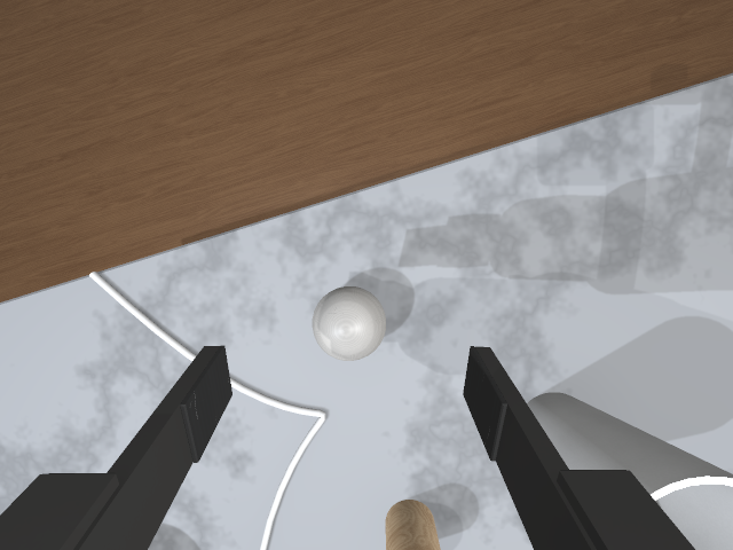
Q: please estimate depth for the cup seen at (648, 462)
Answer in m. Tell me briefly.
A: 0.141 m, roughly.
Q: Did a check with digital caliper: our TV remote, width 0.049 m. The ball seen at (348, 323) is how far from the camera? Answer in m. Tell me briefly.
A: Its depth is about 0.195 m.
